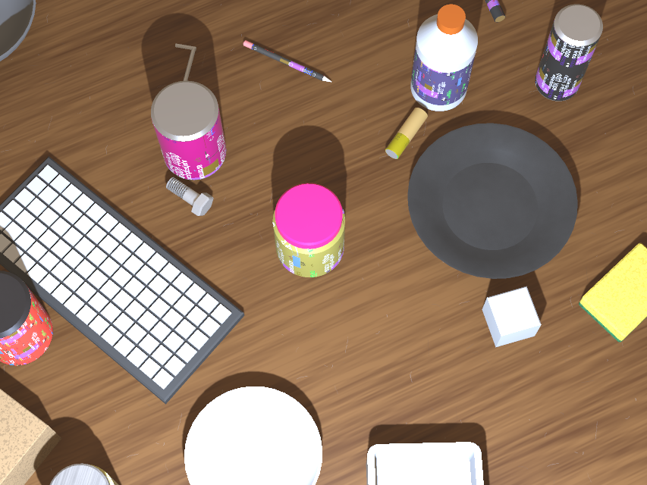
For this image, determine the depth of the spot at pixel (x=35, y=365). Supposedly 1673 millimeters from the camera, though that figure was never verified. About 1266 millimeters.
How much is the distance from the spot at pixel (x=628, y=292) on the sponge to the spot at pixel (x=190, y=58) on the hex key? About 581 millimeters.
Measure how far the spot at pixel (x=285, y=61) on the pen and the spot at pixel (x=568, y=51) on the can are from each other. About 337 millimeters.
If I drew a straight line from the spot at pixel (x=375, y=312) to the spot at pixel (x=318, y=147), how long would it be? About 213 millimeters.
